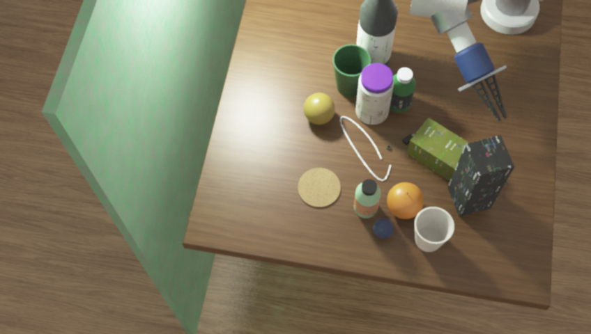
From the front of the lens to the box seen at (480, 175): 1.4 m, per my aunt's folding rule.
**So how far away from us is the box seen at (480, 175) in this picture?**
1.4 m

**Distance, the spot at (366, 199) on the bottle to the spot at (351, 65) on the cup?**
around 0.35 m

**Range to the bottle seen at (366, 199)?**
around 1.51 m

